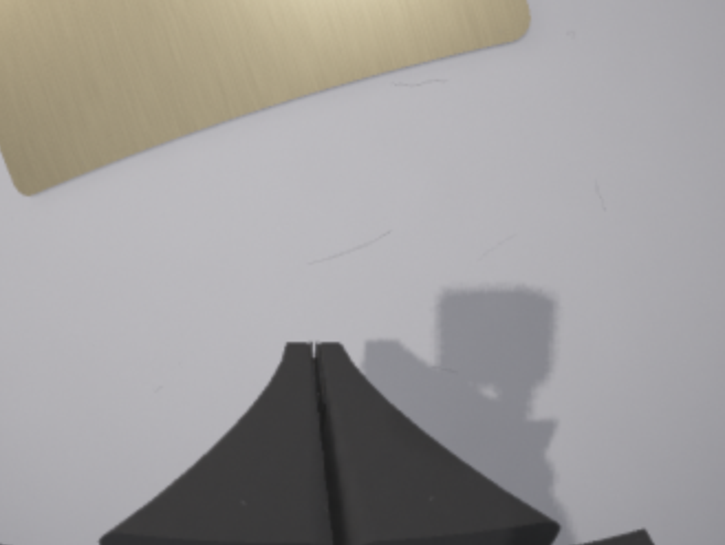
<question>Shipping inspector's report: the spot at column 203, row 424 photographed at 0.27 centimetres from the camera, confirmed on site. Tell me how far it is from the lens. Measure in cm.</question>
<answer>It looks closer to 24.9 centimetres, so I'd double-check that 0.27 centimetres.</answer>
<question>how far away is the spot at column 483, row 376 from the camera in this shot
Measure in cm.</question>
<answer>That's 21.9 centimetres.</answer>
